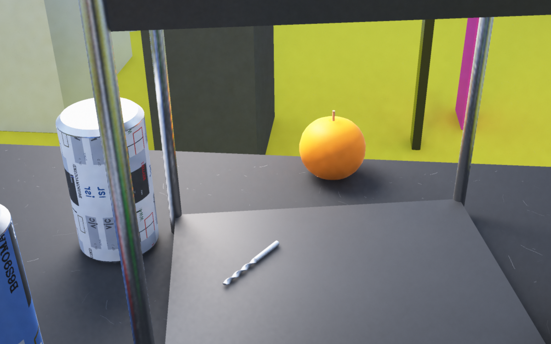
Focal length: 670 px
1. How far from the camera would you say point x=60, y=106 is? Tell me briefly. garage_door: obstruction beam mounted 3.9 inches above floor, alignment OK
Depth: 103 inches.
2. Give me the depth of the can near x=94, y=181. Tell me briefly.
Its depth is about 19.6 inches.
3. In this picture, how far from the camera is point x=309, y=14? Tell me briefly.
About 10.4 inches from the camera.
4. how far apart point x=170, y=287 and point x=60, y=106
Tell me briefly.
Around 90 inches.
